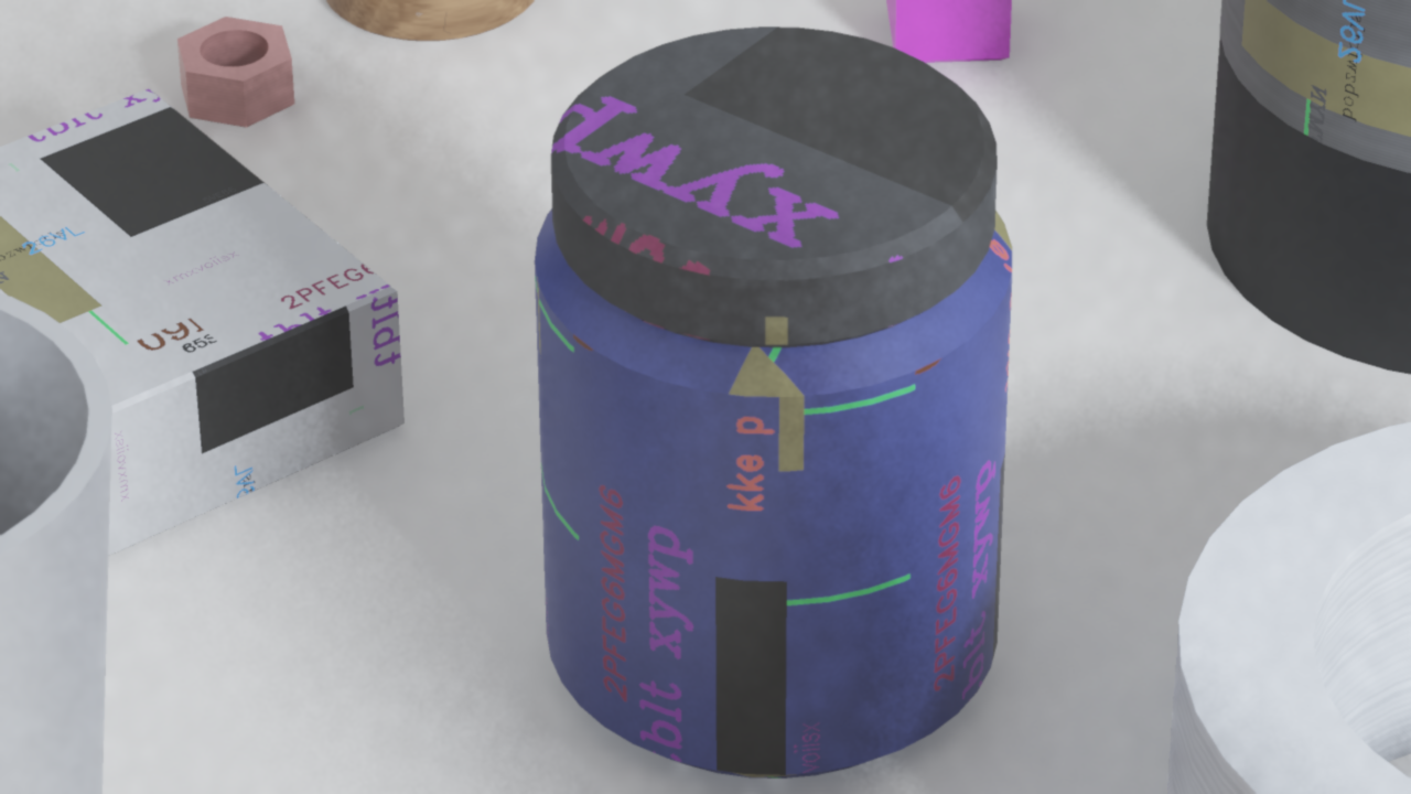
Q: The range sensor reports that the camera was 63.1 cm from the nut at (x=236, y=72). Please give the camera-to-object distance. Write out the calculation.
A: Distance ≈ 63.1 cm, as given
No estimate is needed, so the answer is 63.1 cm.
